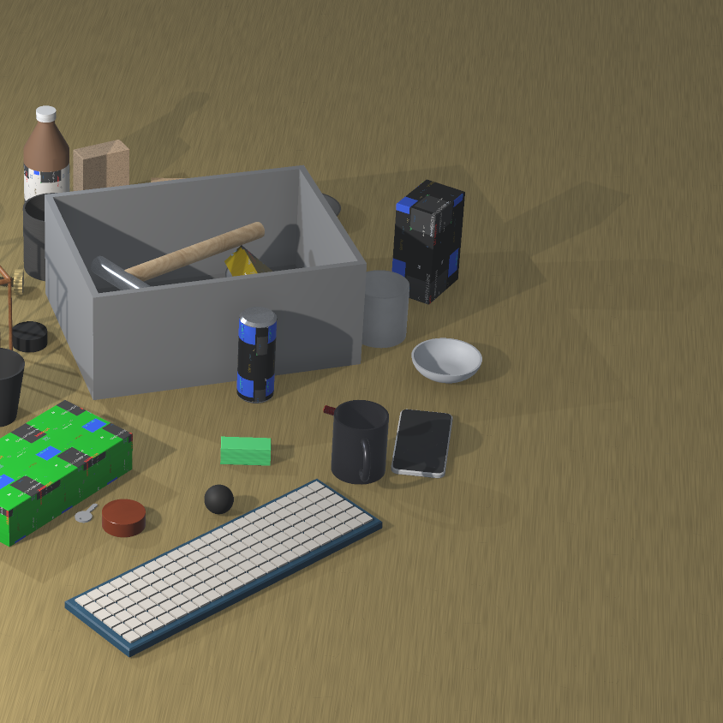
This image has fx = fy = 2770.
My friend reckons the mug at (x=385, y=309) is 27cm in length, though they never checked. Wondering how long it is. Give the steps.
Distance ≈ 408.4 cm
Edge pixels: (383, 347), (388, 271)
Span in the image = √((388 − 383)² + (347 − 271)²) = 76 px
Real span = distance × span in the image ÷ focal length = 408.4 × 76 ÷ 2770 = 11.2 cm
